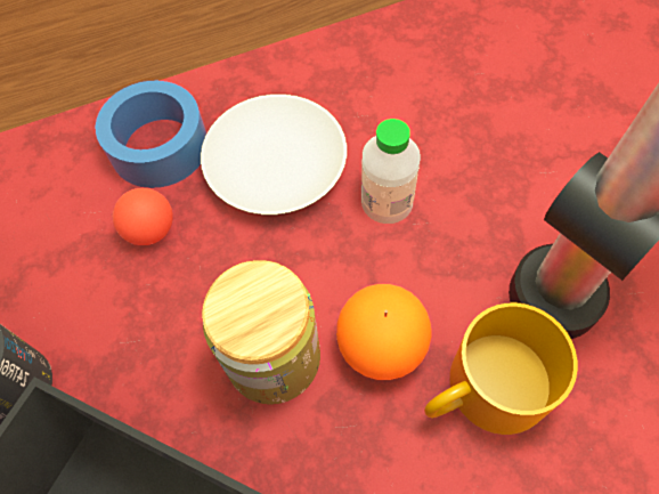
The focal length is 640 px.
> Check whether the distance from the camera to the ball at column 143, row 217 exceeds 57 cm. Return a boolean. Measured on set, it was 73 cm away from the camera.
true
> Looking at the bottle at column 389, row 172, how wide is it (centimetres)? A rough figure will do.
6 cm
